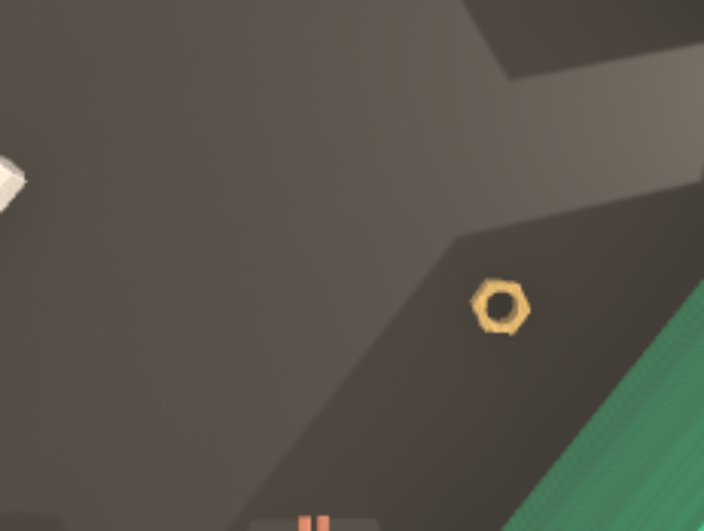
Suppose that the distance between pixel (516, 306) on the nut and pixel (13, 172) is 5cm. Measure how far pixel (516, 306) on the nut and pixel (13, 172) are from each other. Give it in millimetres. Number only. 50
